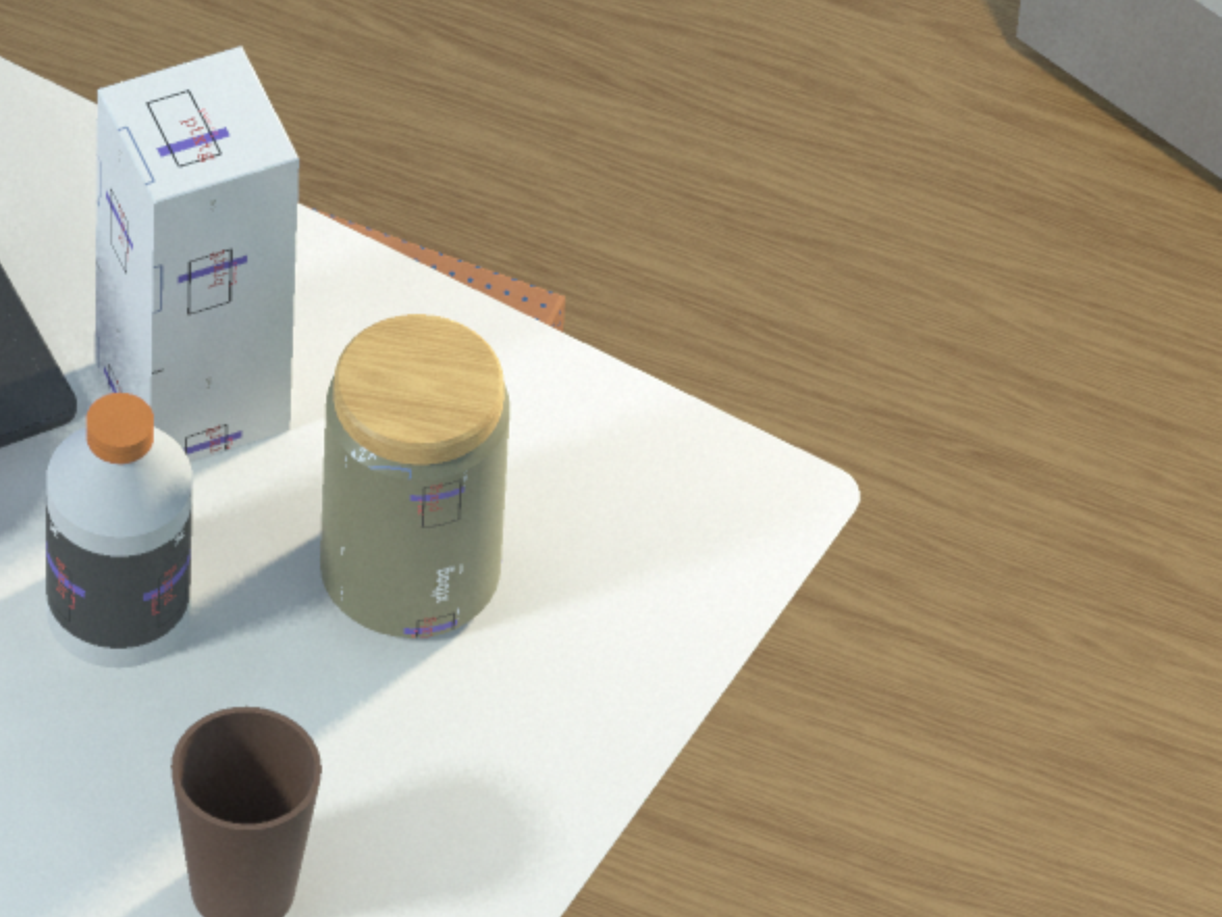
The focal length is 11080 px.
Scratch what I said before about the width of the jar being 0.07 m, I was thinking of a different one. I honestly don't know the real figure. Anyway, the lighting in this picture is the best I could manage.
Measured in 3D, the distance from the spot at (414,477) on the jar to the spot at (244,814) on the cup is 0.17 m.
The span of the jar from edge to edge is 0.08 m.
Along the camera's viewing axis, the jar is 4.89 m out.
